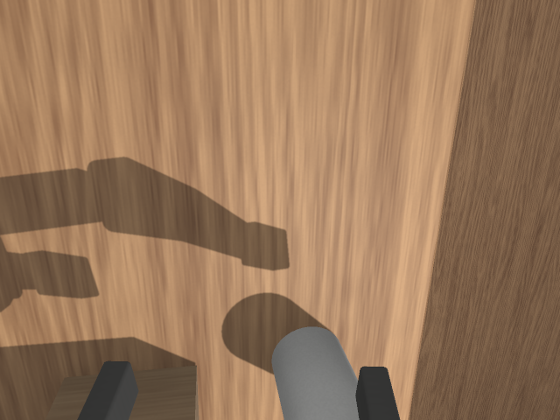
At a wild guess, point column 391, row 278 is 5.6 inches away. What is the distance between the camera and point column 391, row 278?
6.2 inches
